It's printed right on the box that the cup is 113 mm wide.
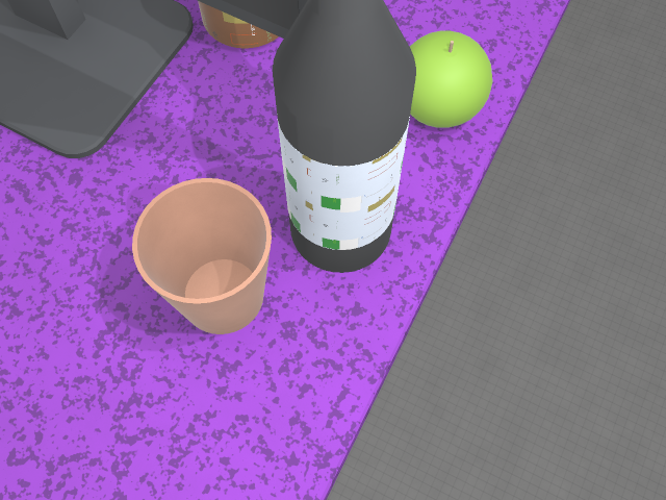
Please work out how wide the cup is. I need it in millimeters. 113 mm.
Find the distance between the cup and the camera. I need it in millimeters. 664 mm.
